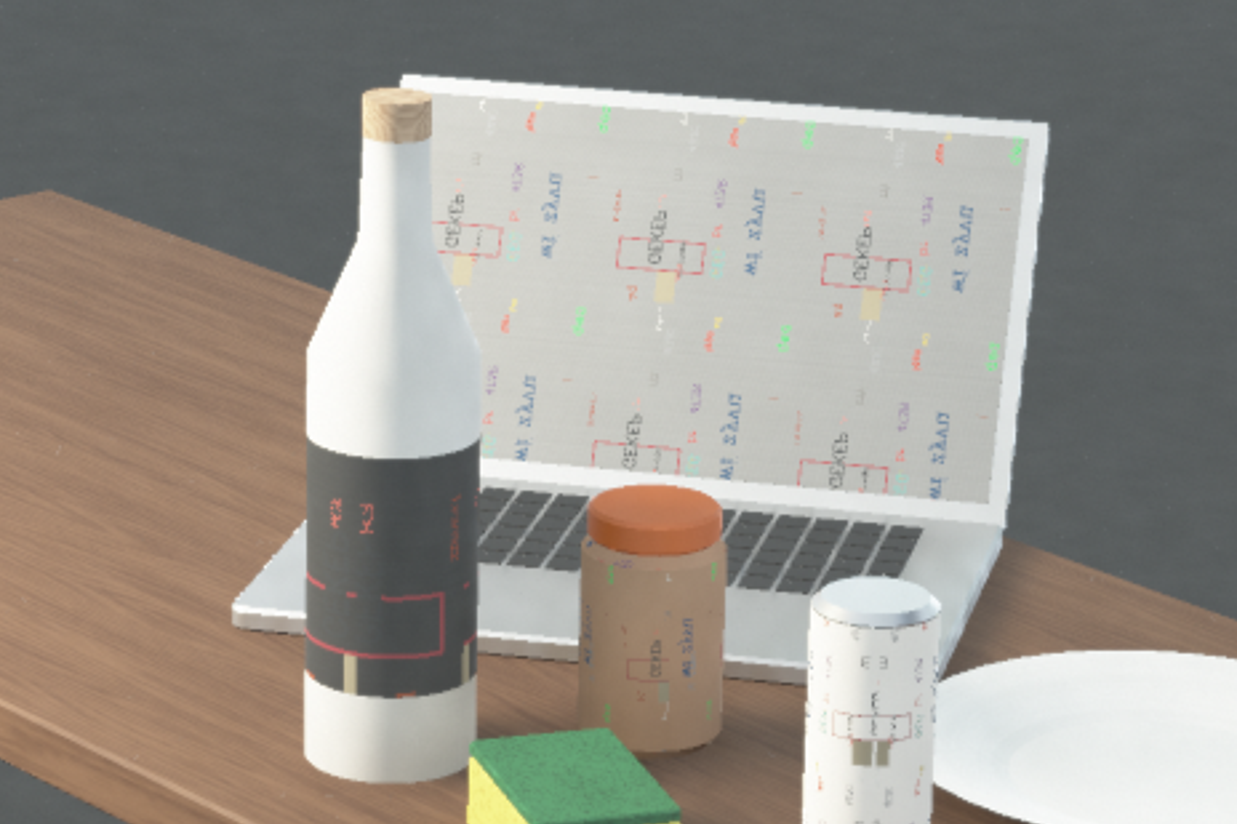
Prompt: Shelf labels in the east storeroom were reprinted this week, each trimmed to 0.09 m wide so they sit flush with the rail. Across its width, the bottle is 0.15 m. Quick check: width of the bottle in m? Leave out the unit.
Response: 0.15

